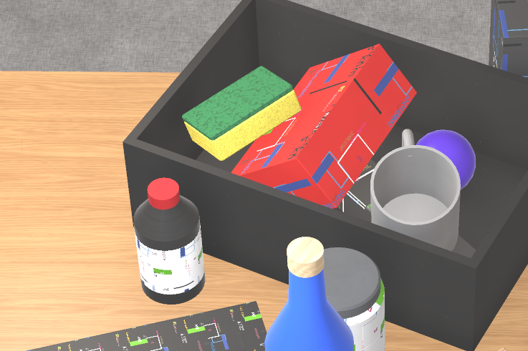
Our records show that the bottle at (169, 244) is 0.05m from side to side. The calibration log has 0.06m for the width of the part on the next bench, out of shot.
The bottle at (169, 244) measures 0.05m across.
